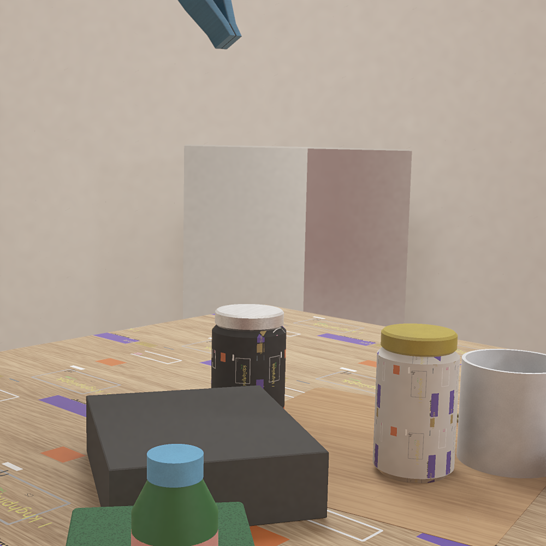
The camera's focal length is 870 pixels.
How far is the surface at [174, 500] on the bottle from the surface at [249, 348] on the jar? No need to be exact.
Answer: Approx. 15 inches
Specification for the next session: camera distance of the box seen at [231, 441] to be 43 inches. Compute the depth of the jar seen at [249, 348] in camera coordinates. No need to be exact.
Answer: Approx. 32 inches
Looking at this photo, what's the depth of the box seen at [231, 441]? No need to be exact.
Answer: Approx. 25 inches
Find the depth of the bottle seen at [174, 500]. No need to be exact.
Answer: Approx. 18 inches
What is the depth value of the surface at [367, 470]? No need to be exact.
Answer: Approx. 29 inches
